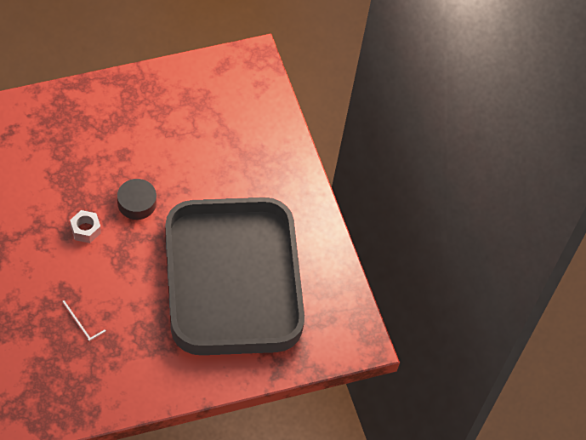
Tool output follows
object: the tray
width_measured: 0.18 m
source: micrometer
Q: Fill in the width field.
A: 0.18 m
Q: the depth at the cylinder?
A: 1.93 m
